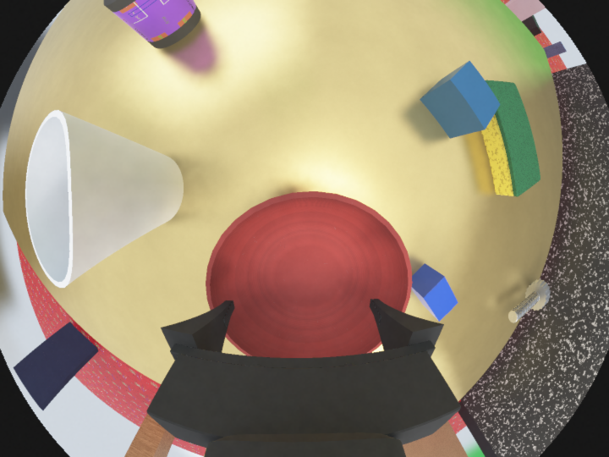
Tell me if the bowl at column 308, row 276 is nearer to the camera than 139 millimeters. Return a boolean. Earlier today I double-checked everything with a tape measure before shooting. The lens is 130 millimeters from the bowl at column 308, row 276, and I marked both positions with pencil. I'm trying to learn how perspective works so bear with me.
true
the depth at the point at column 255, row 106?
111 millimeters
